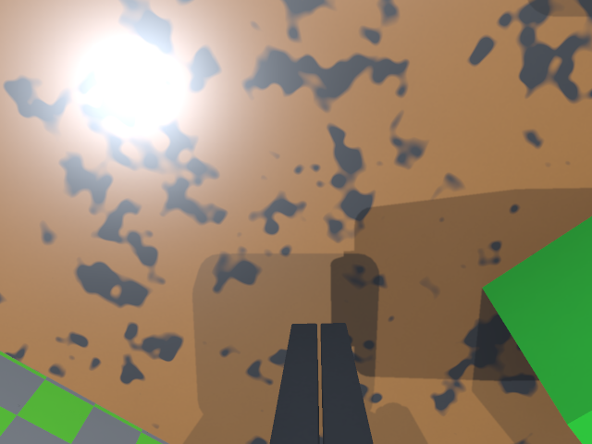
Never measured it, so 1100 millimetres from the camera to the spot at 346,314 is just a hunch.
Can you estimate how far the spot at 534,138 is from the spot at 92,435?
537 millimetres
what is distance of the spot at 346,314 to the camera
137 millimetres
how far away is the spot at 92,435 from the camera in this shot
543 millimetres
